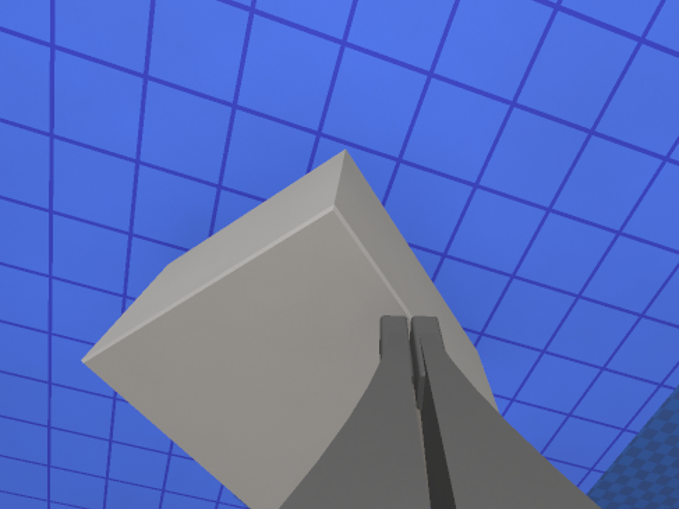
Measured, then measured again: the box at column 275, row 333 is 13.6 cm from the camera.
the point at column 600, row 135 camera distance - 17.2 cm
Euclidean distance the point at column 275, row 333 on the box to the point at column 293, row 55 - 10.5 cm
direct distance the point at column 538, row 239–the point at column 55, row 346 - 24.8 cm
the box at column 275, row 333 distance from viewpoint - 13.6 cm
